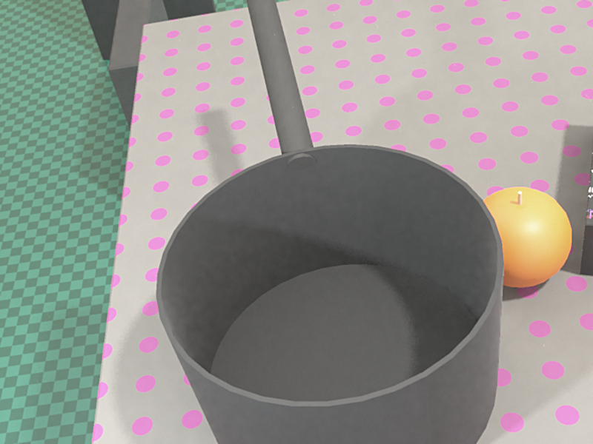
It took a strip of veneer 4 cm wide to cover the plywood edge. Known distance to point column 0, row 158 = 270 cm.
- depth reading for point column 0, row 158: 270 cm
